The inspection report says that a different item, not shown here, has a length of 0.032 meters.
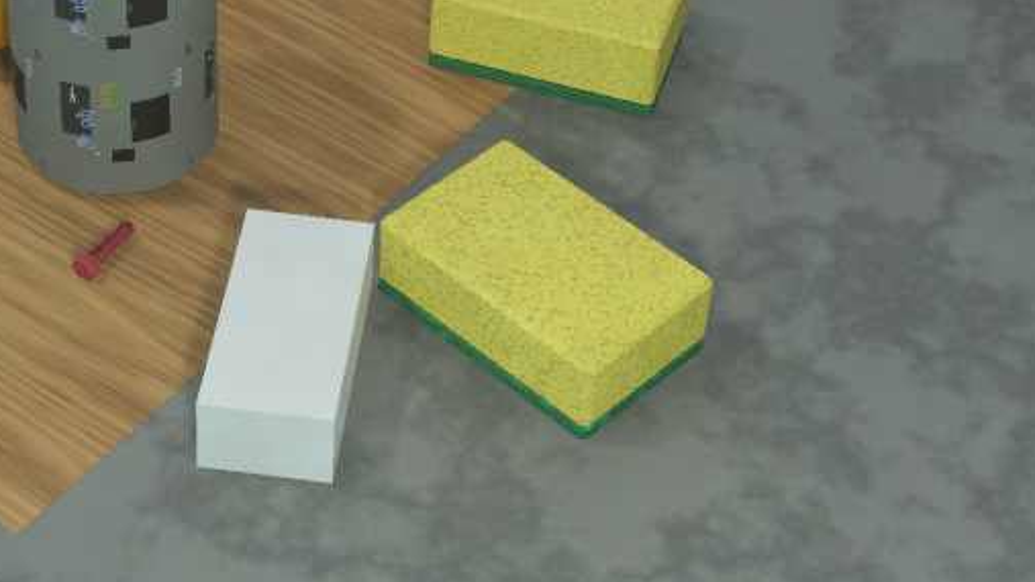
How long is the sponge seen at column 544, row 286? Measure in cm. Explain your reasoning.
Distance ≈ 88.9 cm
Edges: (422, 192), (666, 375)
Apparent size = √((666 - 422)² + (375 - 192)²) = 305 px
Focal length ≈ 2510 px
Actual size = distance · apparent size / focal length = 88.9 · 305 / 2510 = 10.8 cm
